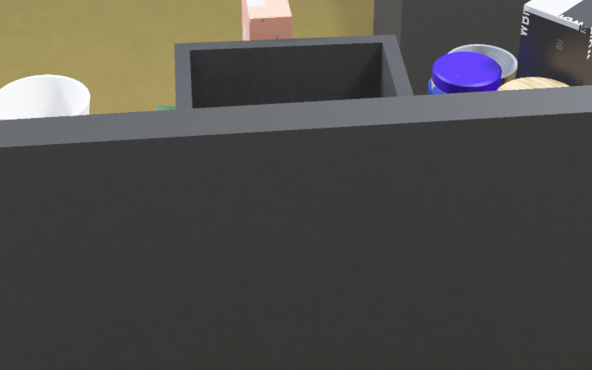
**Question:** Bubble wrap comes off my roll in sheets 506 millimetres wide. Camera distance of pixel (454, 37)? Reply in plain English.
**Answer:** Roughly 2782 millimetres from the viewpoint.

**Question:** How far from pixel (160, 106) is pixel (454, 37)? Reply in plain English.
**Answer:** Around 1548 millimetres.

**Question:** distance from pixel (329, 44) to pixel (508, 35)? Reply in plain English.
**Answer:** 1635 millimetres

